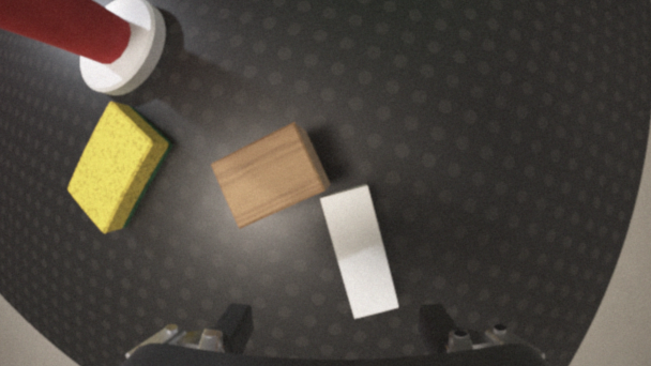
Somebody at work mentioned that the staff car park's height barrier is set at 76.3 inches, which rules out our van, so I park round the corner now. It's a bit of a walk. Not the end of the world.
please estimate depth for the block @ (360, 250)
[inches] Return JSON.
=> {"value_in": 8.3}
